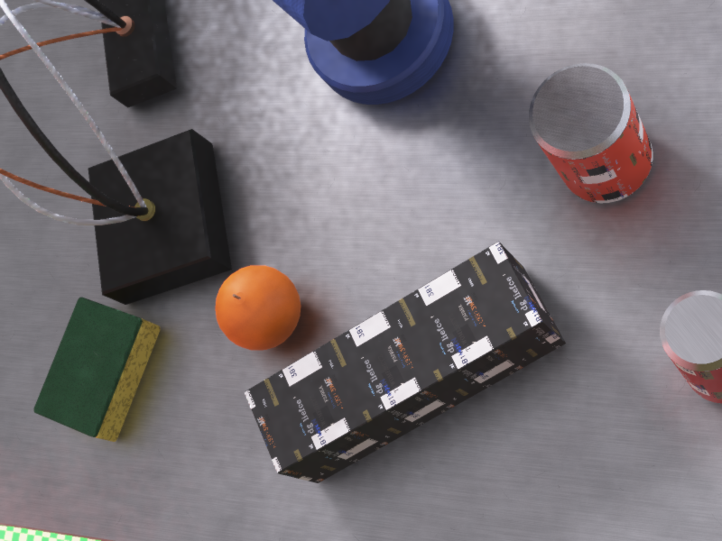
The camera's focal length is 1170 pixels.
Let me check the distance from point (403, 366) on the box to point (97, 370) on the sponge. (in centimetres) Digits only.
30.5
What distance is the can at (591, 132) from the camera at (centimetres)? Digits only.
83.3
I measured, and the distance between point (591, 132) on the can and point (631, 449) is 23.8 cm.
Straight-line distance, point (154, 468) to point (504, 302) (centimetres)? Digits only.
36.2
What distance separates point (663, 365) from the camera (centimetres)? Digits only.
88.1
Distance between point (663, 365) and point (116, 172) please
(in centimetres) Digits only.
51.6
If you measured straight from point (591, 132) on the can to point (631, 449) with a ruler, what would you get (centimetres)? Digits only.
23.8
